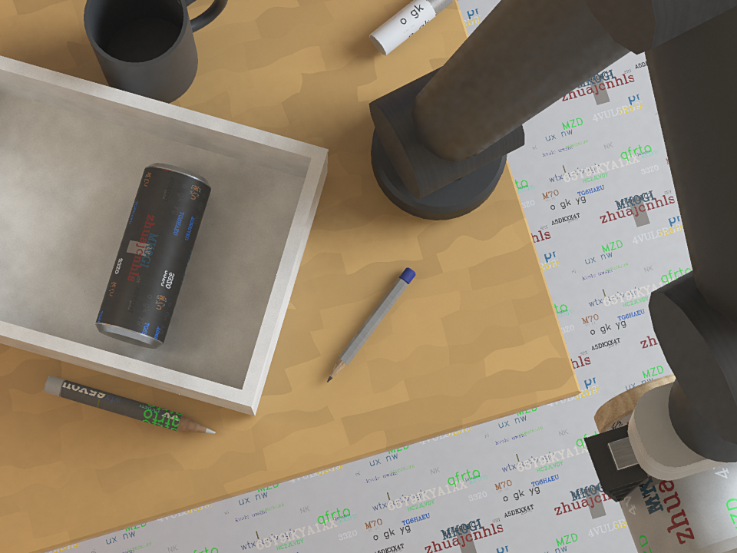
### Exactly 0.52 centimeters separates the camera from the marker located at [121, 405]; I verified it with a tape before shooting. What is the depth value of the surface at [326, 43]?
The surface at [326, 43] sits about 131.1 centimeters away.

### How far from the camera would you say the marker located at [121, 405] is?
0.52 centimeters can't be right. It looks like about 124.1 centimeters.

